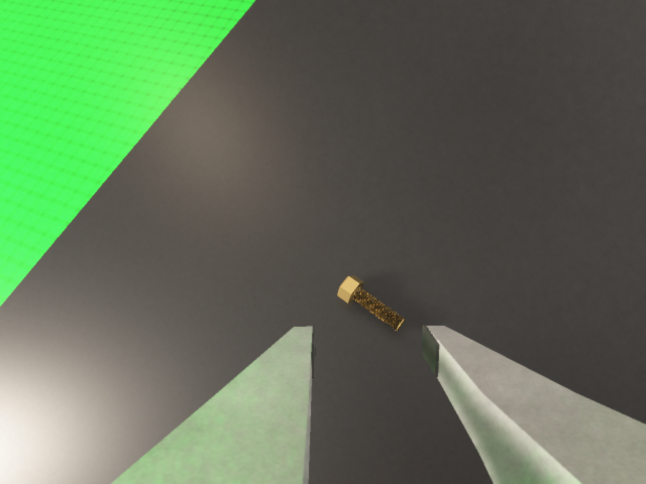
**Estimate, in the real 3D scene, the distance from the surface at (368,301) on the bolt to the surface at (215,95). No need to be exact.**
approx. 0.2 meters

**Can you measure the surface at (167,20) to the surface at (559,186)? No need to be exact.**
approx. 0.34 meters

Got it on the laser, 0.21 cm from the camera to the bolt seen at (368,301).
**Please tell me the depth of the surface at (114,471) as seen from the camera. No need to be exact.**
approx. 0.2 meters

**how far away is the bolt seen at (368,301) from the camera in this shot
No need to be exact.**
Roughly 0.21 meters. The 0.21 cm figure must have the wrong number or unit.

